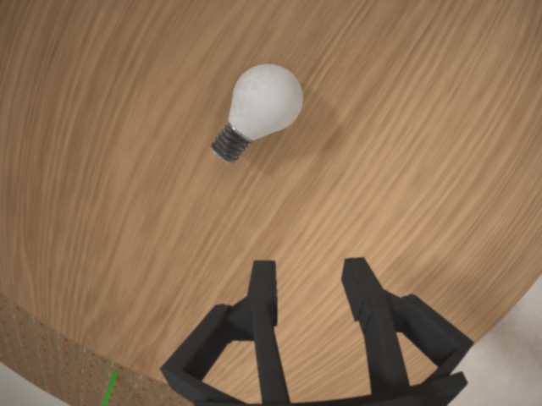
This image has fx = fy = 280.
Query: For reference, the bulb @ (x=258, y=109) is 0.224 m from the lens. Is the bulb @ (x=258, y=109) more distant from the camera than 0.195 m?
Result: yes
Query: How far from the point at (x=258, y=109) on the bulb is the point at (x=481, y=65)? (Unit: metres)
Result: I get 0.305 m.
